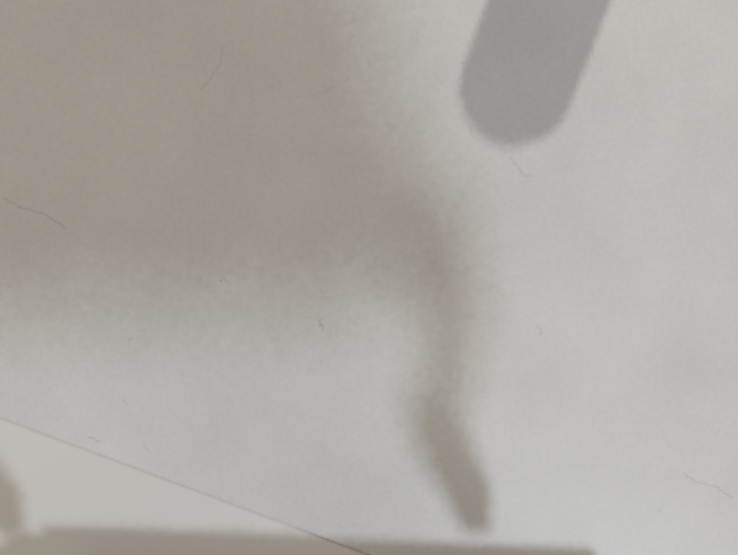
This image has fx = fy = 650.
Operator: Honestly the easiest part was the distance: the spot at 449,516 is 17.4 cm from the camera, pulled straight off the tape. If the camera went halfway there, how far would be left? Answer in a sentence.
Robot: It works out to 8.7 cm.
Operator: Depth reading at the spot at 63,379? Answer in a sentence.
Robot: The depth of the spot at 63,379 is 16.6 cm.
